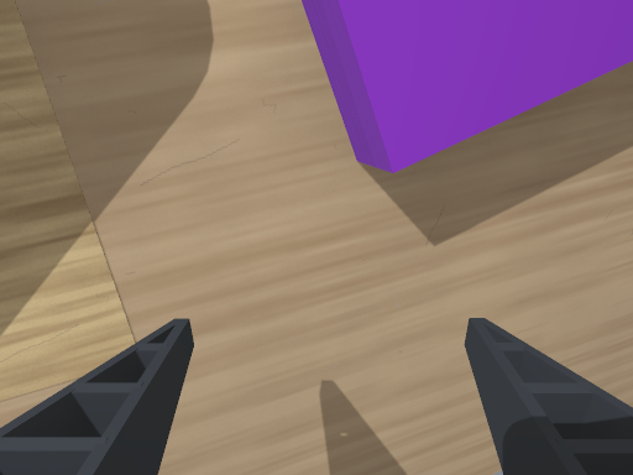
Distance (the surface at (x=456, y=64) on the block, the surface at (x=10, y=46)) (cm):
13.7
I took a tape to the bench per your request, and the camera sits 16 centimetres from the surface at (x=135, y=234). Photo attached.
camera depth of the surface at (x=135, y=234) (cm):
16
